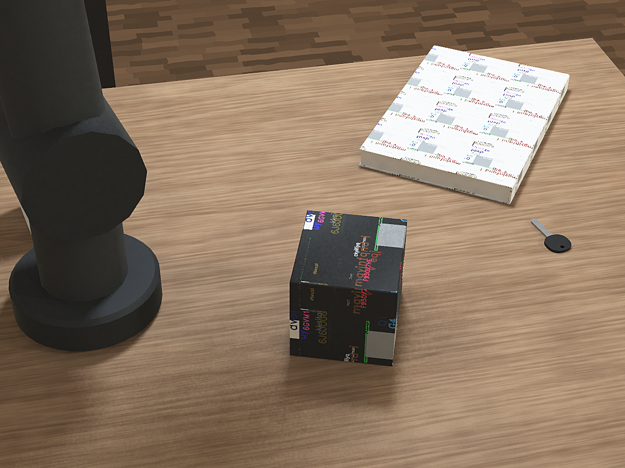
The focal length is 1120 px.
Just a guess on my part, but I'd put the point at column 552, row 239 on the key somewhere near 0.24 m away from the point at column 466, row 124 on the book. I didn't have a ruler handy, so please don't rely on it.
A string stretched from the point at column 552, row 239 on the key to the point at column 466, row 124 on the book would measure 0.183 m.
